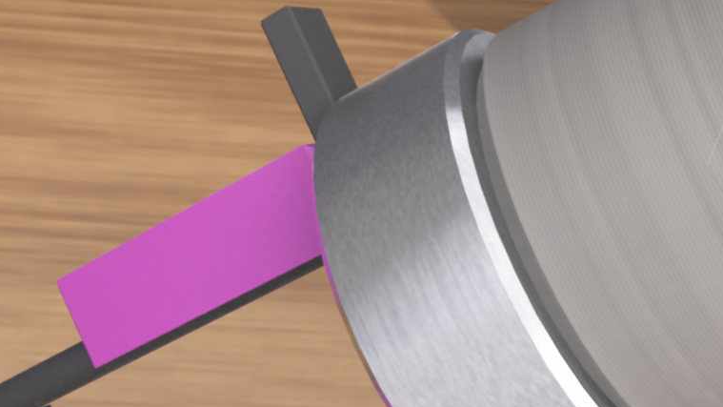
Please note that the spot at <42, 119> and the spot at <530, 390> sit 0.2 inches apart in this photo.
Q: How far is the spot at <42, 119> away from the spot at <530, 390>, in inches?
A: 0.2 inches can't be right. It looks like about 12.2 inches.
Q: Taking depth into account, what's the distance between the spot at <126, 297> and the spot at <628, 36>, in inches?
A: Approx. 4 inches.
